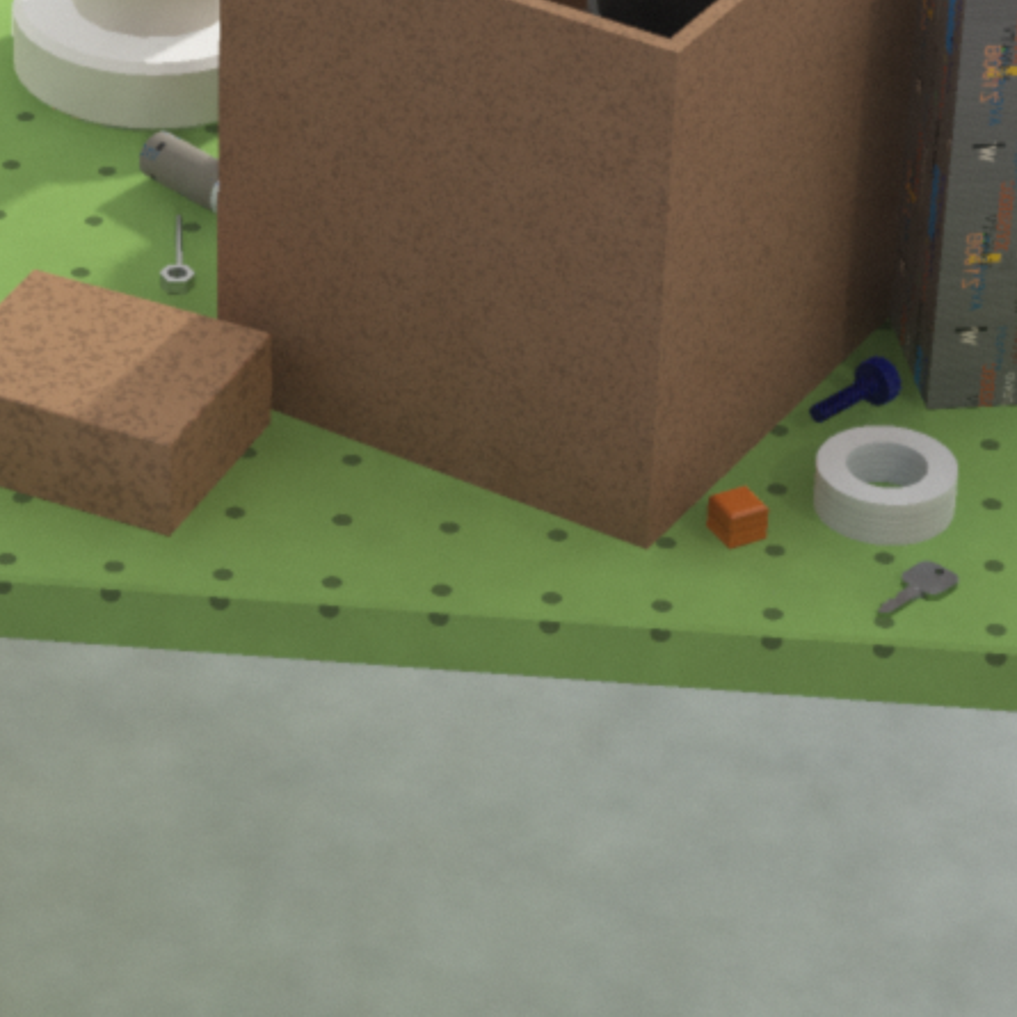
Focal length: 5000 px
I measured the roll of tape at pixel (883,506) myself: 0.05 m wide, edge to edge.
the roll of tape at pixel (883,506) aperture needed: 0.05 m
